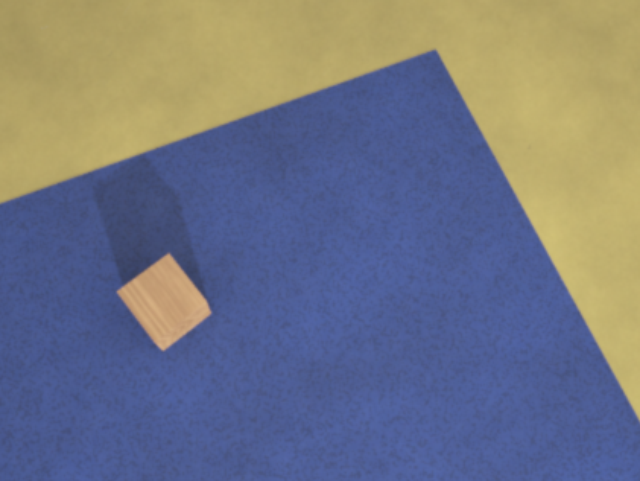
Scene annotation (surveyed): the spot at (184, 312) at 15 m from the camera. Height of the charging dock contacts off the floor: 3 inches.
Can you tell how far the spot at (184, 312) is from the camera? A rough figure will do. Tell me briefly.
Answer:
15 m can't be right. It looks like about 15 inches.
